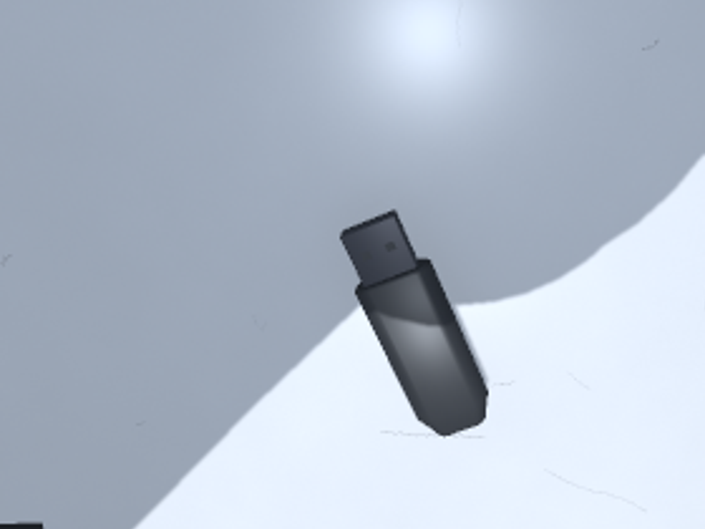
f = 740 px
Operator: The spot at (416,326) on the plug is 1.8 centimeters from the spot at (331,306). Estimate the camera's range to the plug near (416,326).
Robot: 13.7 centimeters
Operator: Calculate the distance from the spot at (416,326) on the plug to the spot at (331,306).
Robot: 1.8 centimeters
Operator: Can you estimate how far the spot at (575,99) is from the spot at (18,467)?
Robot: 13.6 centimeters
